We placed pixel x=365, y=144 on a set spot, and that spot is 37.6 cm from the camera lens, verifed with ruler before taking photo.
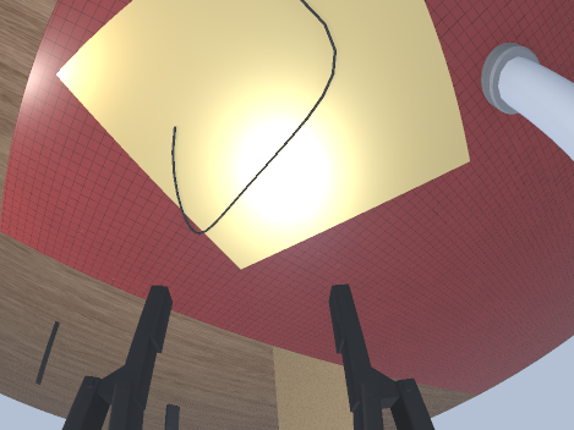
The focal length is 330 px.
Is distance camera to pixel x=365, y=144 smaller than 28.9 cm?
No
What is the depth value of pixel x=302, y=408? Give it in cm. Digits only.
136.4
